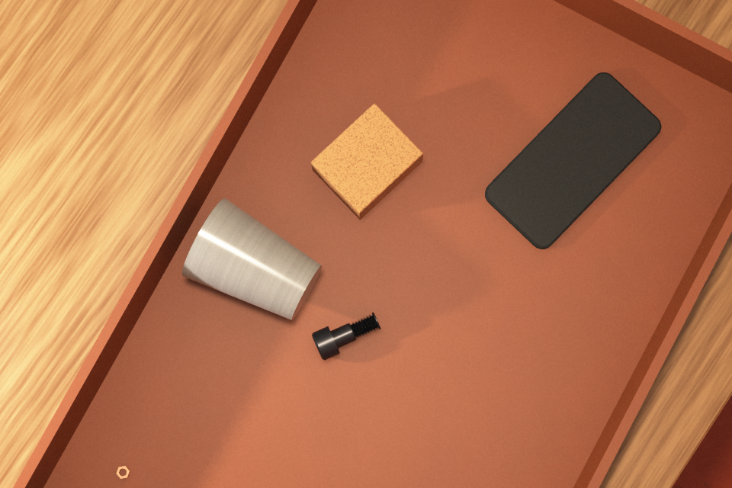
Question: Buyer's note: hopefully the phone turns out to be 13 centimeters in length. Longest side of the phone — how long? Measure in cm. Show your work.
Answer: Distance from the camera ≈ 126.0 cm
Endpoints: (511, 223), (634, 97)
Apparent size = √((634 − 511)² + (223 − 97)²) = 176 px
Focal length ≈ 1500 px
True size = distance from the camera × apparent size ÷ focal length = 126.0 × 176 ÷ 1500 = 14.8 cm
